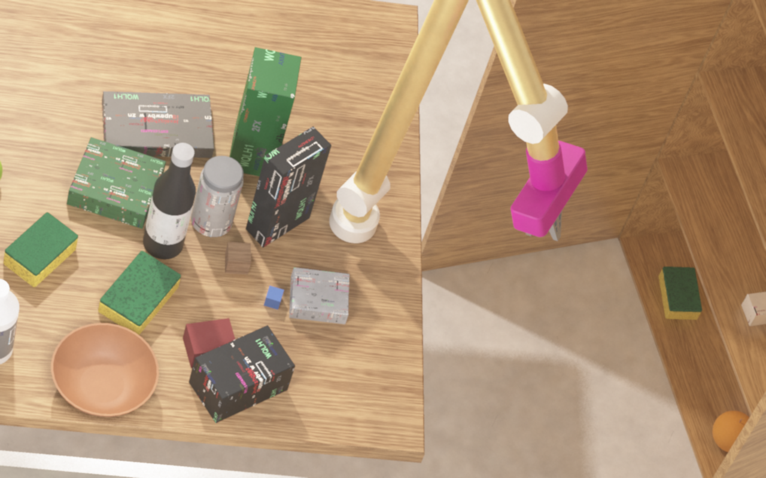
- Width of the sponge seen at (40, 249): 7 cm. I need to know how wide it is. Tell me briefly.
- 7 cm
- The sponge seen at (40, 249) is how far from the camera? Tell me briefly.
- 391 cm.
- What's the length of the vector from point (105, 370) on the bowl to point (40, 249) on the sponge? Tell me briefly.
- It comes to 21 cm.
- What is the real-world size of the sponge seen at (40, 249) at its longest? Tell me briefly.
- 10 cm.
